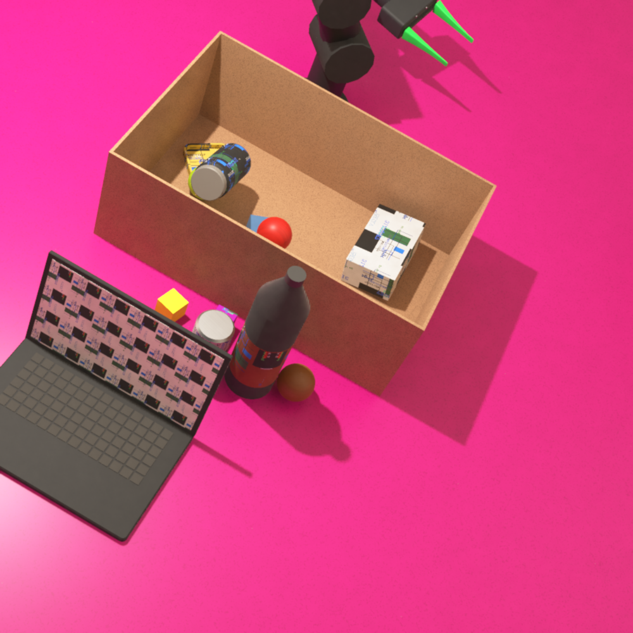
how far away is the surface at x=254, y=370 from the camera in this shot About 1.72 meters.
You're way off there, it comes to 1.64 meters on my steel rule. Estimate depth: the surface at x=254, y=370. 1.64 meters.
